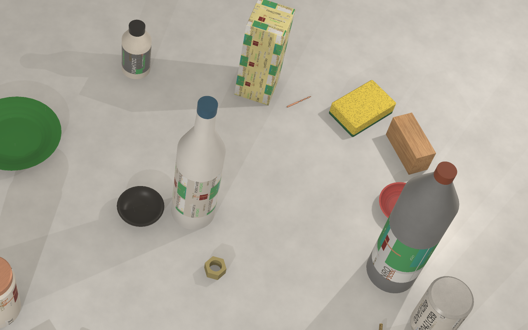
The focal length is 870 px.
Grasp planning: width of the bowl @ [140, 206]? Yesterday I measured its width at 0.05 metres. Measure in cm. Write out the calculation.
Real span = 5.0 cm (your figure)
Answer: 5.0 cm
